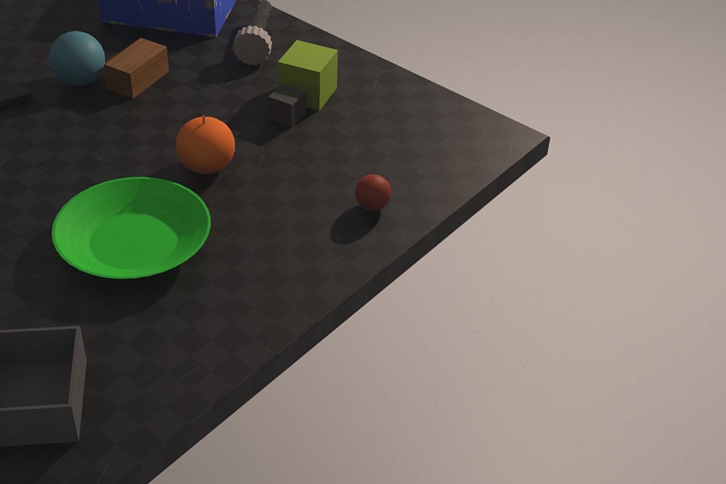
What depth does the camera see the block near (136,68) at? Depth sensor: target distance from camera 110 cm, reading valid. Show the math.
Depth ≈ 110.0 cm (given)
There's nothing to calculate: the depth is 110.0 cm.
